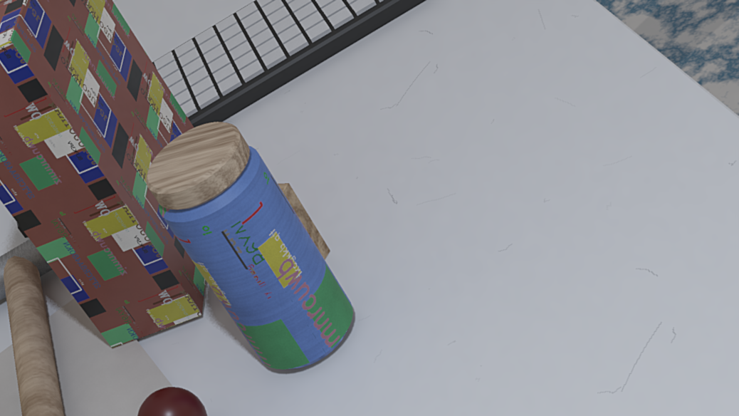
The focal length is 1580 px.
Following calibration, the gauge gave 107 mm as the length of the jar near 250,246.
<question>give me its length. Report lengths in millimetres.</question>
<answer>107 mm</answer>
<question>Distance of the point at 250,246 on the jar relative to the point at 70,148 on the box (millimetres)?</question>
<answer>Approximately 98 mm</answer>
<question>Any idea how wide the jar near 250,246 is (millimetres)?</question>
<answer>Approximately 43 mm</answer>
